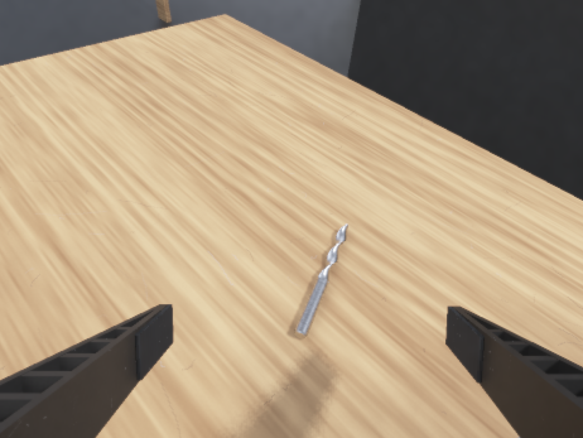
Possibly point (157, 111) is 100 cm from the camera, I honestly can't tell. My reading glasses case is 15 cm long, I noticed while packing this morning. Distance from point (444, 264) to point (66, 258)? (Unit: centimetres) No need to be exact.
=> Estimated: 22 cm.
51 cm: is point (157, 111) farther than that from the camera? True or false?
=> false
